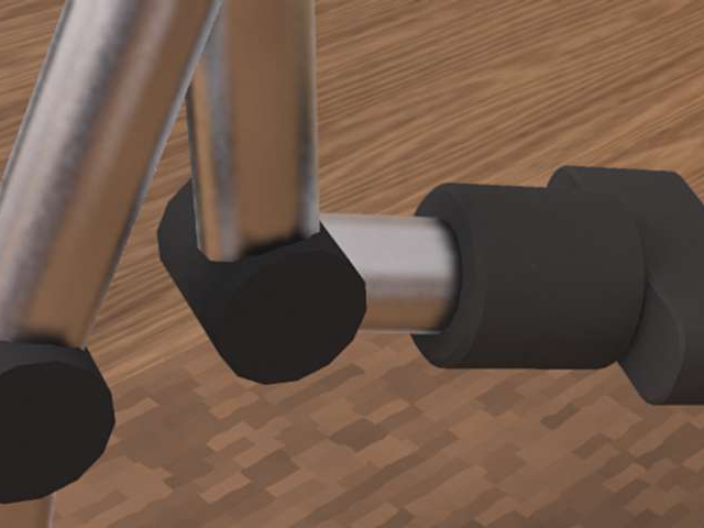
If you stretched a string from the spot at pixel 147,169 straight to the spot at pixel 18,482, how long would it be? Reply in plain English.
Taking depth into account, the spot at pixel 147,169 and the spot at pixel 18,482 are 11.2 cm apart.

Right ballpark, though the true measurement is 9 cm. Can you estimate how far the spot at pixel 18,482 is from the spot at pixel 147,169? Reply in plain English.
The straight-line distance between the spot at pixel 147,169 and the spot at pixel 18,482 is 9 cm.

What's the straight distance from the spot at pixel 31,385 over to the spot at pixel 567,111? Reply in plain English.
Between the spot at pixel 31,385 and the spot at pixel 567,111, the distance is 202.7 cm.

